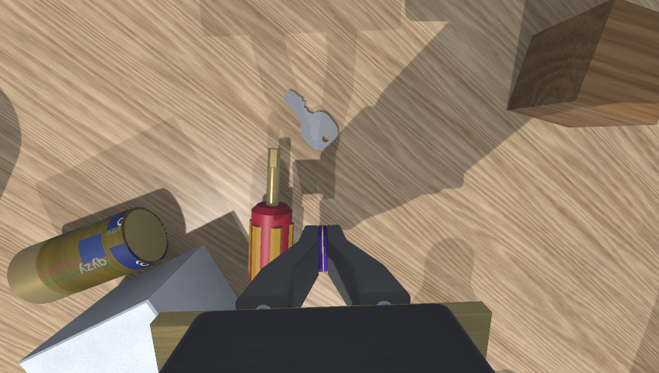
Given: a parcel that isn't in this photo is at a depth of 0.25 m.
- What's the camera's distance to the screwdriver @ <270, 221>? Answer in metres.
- About 0.14 m.
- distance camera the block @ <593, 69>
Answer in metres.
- About 0.12 m.
